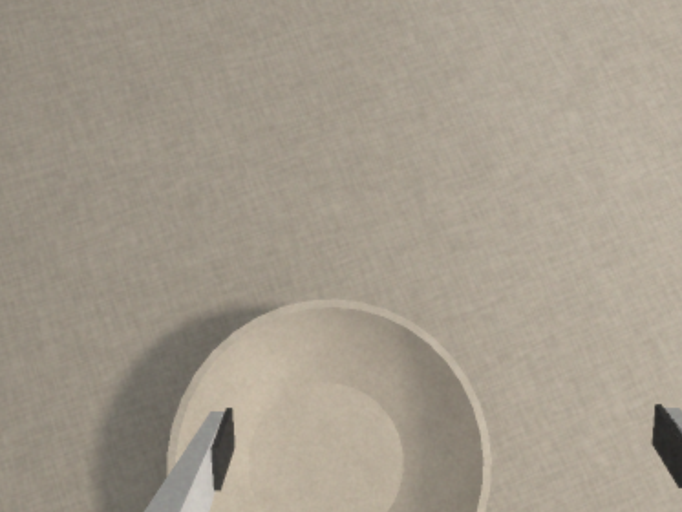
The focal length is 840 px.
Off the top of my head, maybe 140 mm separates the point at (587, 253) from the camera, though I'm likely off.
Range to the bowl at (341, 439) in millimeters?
331
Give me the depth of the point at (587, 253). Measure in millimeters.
366
